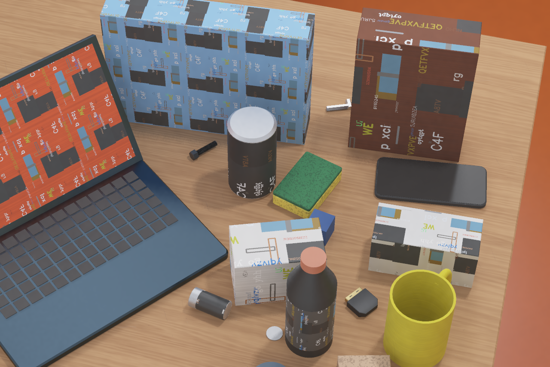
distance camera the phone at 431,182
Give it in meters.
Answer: 1.7 metres from the camera.
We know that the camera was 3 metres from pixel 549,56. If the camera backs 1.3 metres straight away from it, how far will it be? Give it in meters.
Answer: That would be 4.3 metres.
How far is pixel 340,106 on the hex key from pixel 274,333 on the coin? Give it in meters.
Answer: It comes to 0.41 metres.
